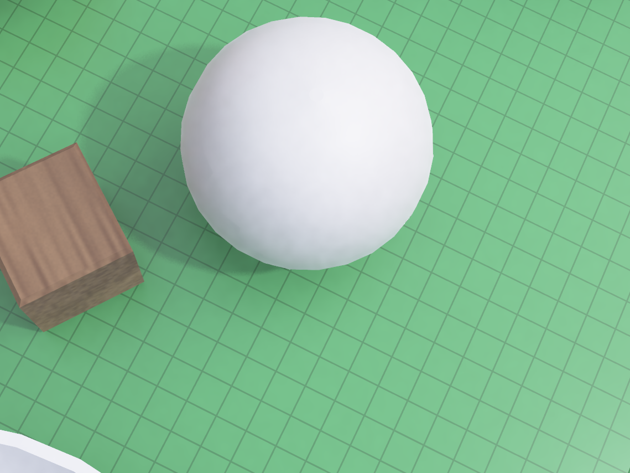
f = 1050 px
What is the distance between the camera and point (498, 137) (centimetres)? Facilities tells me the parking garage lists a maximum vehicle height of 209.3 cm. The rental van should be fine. Estimated at 31.8 cm.
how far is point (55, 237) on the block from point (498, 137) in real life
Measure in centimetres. Approximately 13.7 cm.
